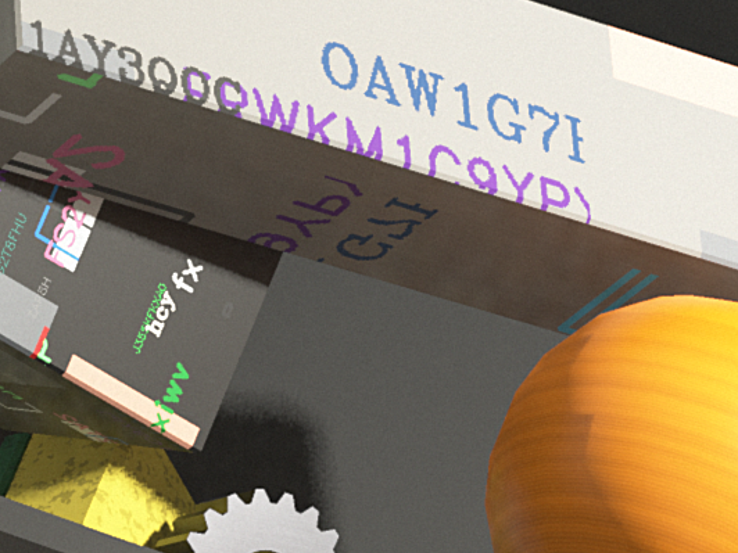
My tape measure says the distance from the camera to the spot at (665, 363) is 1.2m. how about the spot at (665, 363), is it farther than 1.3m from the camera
no

